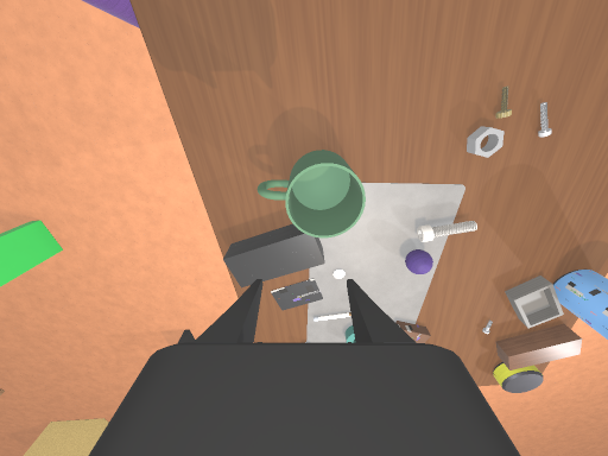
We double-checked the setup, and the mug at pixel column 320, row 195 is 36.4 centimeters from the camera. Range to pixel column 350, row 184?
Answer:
It's 34.7 centimeters away.
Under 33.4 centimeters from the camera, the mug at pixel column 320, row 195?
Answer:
No.
